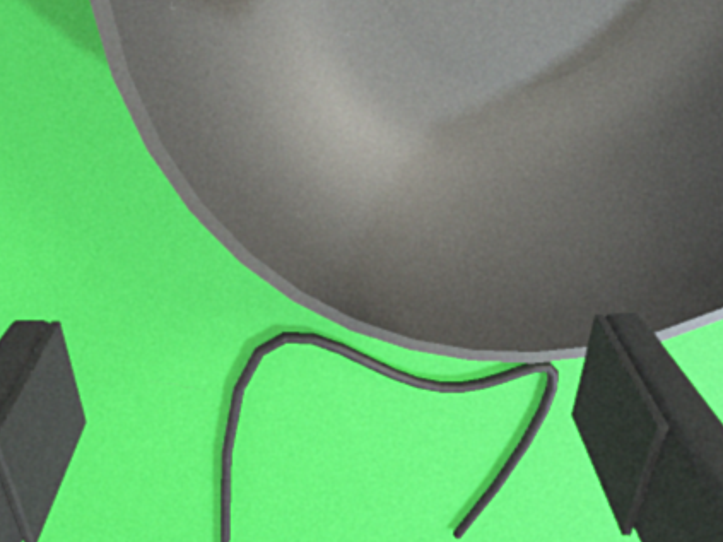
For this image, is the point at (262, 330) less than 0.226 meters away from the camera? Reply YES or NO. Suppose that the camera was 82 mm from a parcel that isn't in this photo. YES
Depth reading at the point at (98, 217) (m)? Approximately 0.173 meters
